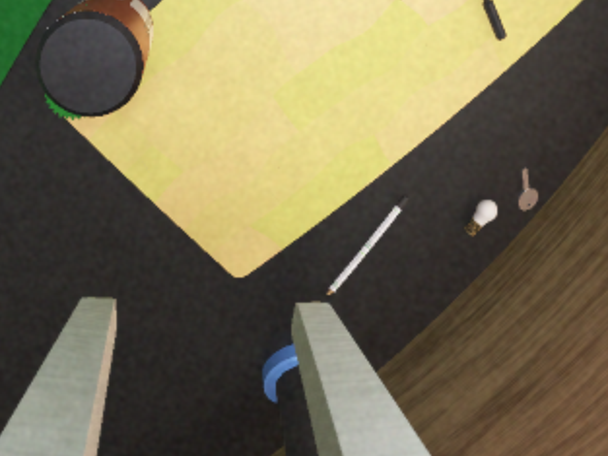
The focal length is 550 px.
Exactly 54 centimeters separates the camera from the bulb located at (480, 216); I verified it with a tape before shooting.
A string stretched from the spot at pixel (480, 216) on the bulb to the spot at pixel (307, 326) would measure 47 centimeters.
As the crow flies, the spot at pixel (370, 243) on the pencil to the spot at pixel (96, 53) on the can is 33 centimeters.
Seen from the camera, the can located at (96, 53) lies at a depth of 29 centimeters.
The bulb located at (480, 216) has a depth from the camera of 54 centimeters.
